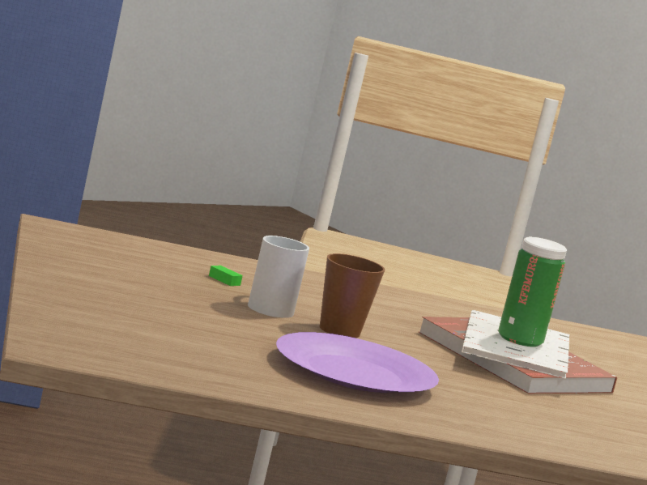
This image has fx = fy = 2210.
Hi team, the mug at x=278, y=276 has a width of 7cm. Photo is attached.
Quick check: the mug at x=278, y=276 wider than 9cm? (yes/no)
no
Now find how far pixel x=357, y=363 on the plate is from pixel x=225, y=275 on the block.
It comes to 36cm.
